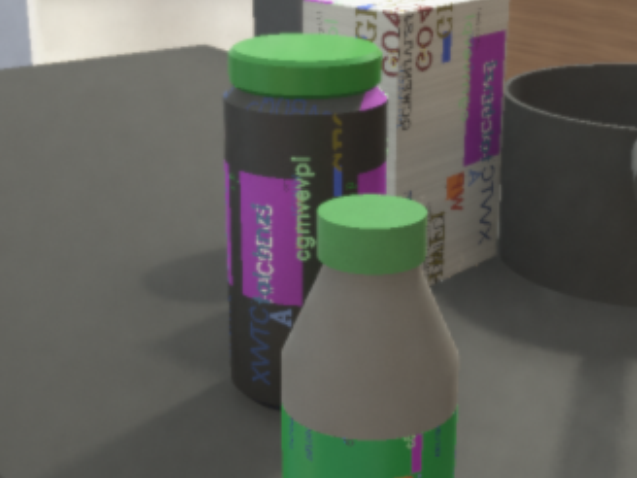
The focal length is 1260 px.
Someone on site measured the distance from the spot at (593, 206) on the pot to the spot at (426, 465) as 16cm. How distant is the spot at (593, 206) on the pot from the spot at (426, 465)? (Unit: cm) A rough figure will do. 16cm.
